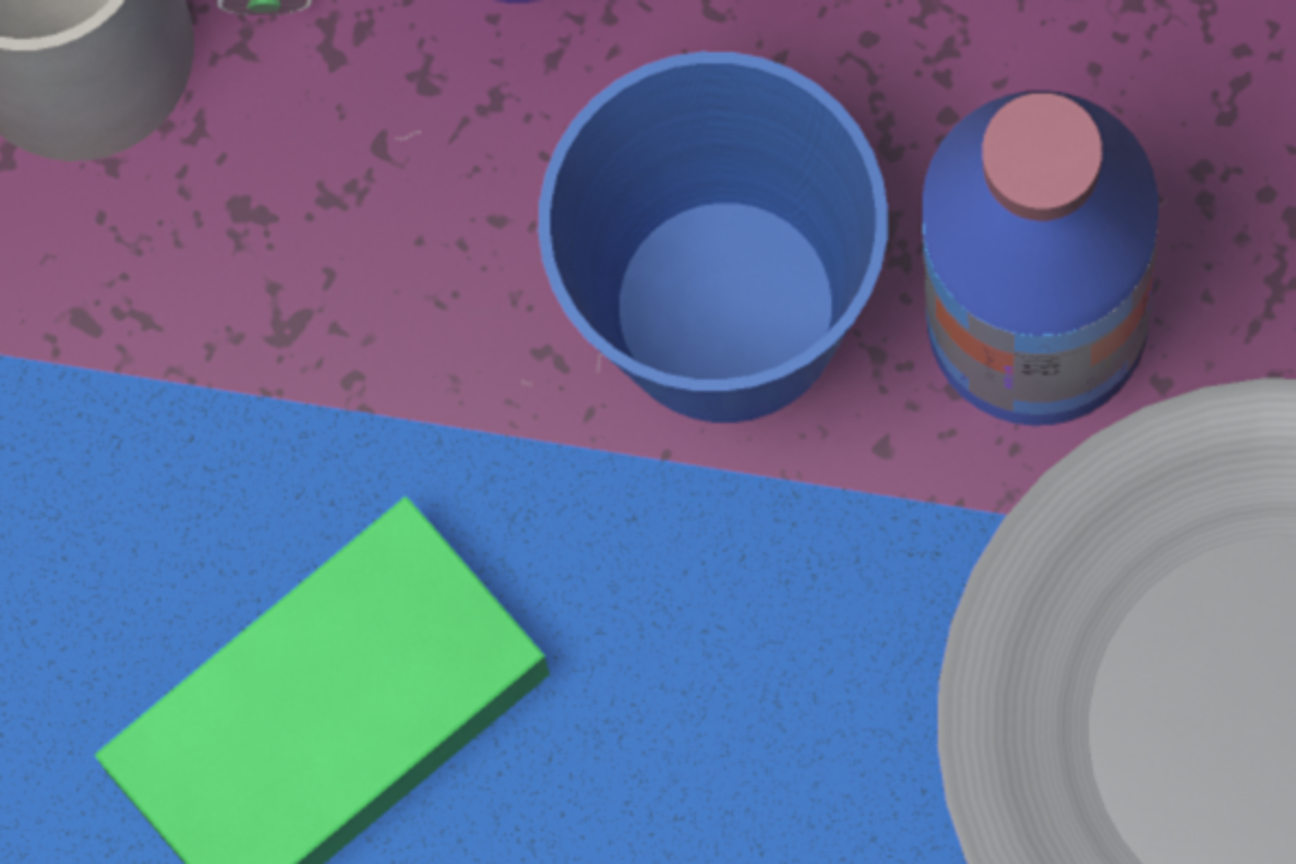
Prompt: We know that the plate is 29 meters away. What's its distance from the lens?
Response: 29 meters can't be right. It looks like about 2.08 meters.

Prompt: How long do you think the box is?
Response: 0.11 meters, roughly.

